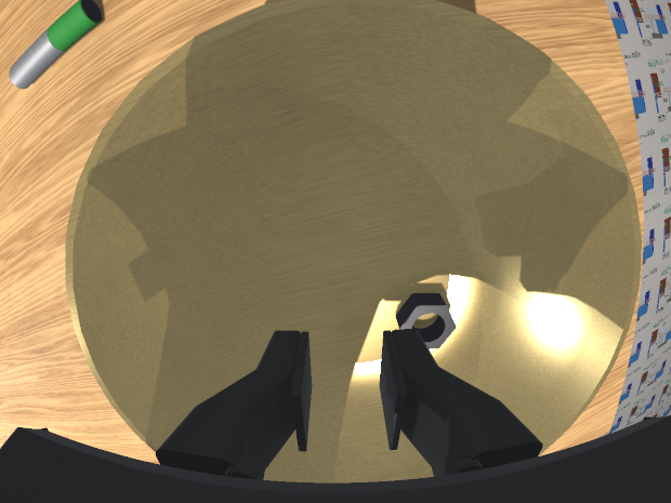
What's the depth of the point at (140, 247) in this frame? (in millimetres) about 92 mm
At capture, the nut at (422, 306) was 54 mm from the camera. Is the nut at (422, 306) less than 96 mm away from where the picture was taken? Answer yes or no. yes
